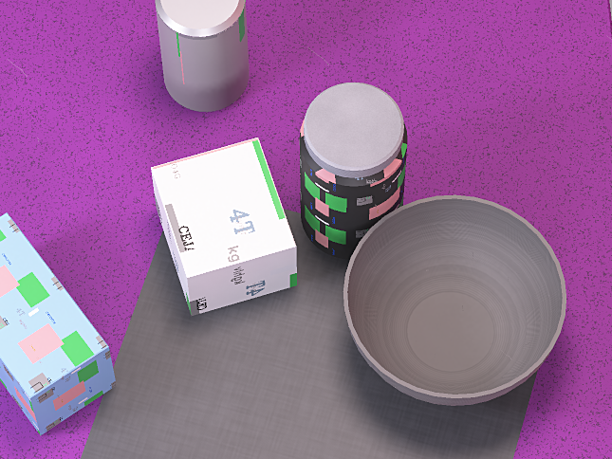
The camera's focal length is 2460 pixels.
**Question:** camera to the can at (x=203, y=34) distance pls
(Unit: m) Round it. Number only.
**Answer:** 1.8

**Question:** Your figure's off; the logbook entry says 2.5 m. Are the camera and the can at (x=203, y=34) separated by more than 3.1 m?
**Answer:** No.

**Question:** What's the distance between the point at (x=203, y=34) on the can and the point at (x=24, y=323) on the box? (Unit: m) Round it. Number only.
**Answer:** 0.3

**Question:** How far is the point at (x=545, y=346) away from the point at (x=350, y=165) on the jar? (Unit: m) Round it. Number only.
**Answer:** 0.3

